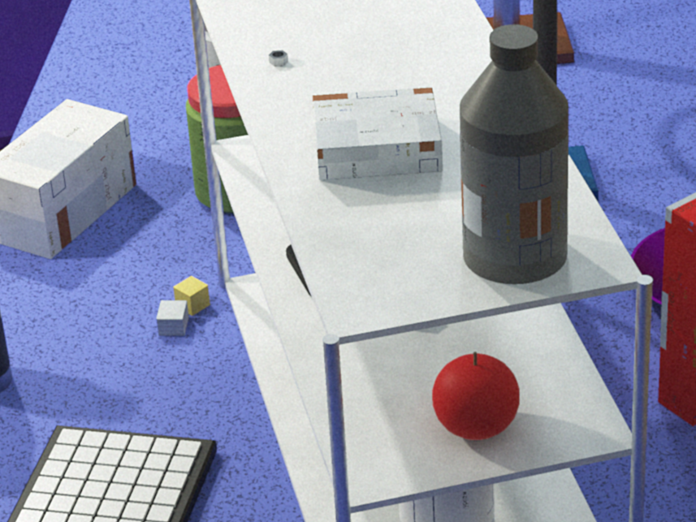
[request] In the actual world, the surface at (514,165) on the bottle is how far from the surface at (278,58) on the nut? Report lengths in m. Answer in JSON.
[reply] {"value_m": 0.34}
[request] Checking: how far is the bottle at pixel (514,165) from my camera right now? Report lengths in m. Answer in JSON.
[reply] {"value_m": 1.35}
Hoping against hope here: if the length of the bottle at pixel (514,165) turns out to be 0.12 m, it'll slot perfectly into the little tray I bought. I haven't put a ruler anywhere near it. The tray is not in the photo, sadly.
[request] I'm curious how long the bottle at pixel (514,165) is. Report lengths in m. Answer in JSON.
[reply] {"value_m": 0.17}
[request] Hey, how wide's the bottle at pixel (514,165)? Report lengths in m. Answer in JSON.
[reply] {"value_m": 0.07}
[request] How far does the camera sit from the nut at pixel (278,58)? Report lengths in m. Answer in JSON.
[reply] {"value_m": 1.63}
